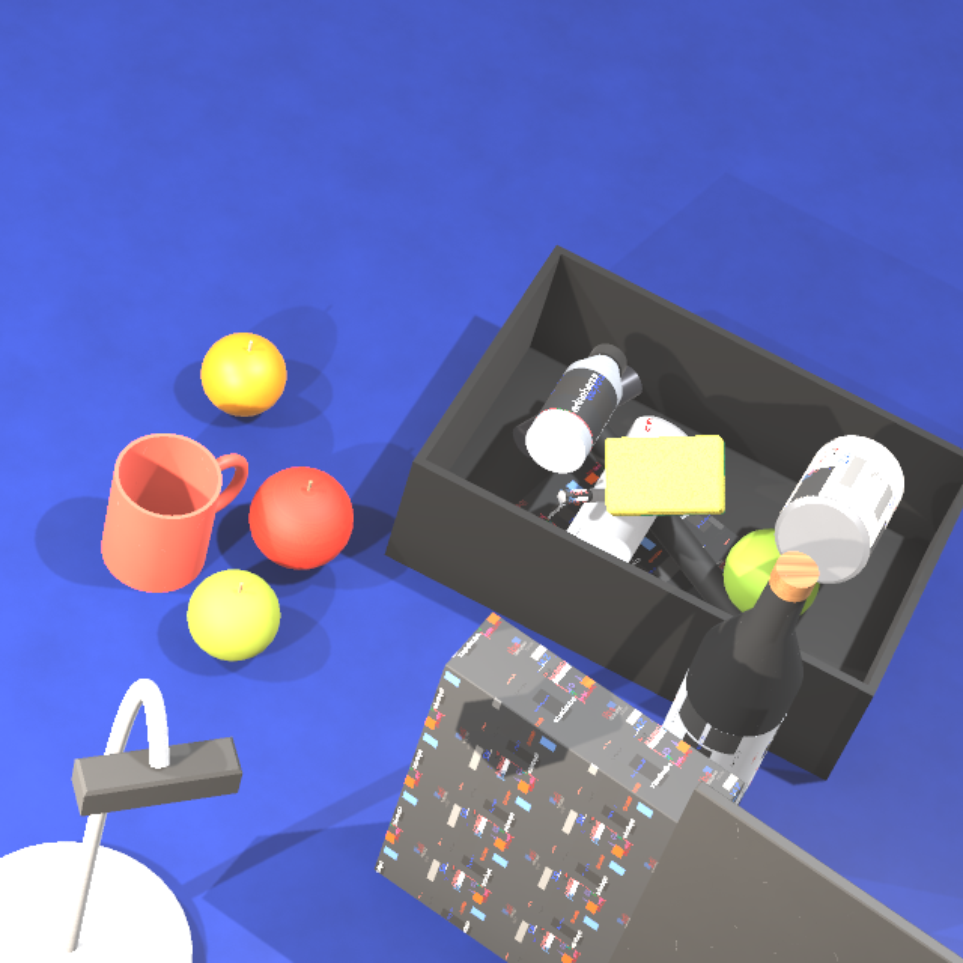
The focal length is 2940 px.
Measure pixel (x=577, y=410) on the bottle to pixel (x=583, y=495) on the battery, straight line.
Roughly 0.07 metres
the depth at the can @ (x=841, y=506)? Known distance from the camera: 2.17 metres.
2.17 metres
